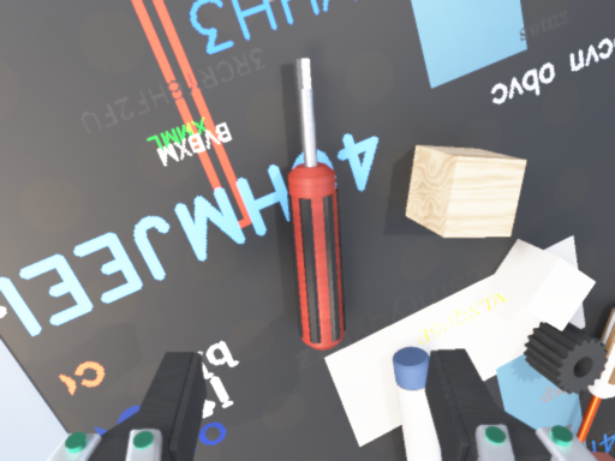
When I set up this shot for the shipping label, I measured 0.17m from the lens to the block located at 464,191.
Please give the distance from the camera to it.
0.17m

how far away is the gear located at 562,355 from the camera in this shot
0.221m

